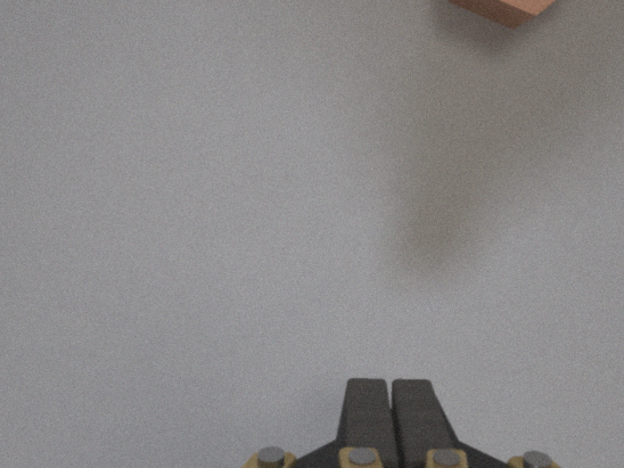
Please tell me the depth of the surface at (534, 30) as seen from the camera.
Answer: It's roughly 6 in from the lens.
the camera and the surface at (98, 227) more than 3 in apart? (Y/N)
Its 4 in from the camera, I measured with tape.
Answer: Y
